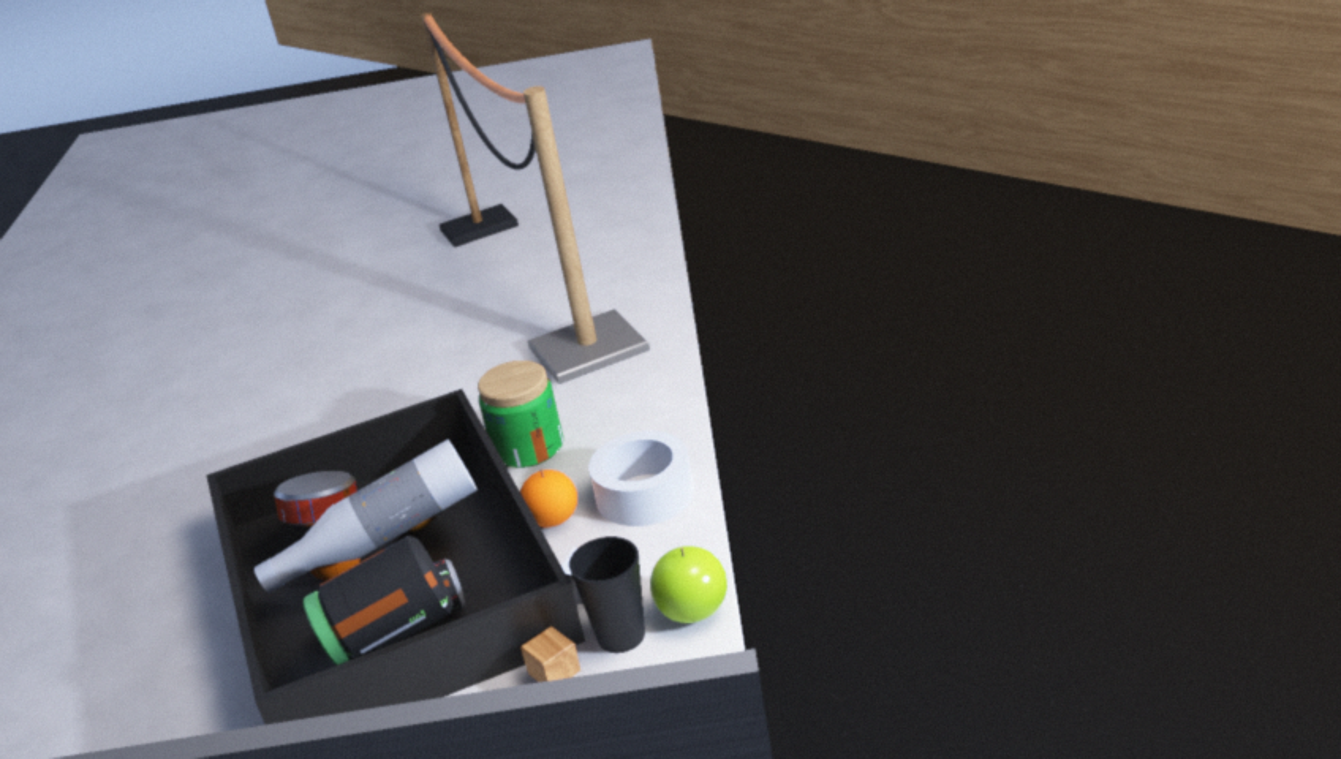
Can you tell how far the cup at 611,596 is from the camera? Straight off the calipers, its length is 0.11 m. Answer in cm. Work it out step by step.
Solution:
Real size = 11.0 cm (your figure)
Edges: (602, 536), (611, 651)
Size in the image = √((611 - 602)² + (651 - 536)²) = 115 px
Focal length ≈ 1430 px
Depth = focal length × real size / size in the image = 1430 × 11.0 / 115 = 136.8 cm
